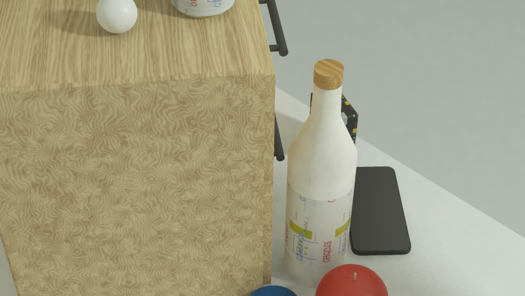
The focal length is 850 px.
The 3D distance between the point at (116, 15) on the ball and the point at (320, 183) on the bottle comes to 27.7cm.
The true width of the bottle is 7.4cm.
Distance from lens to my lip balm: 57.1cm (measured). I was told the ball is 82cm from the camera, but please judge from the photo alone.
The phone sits 110.3cm from the camera.
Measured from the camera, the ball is 81cm away.
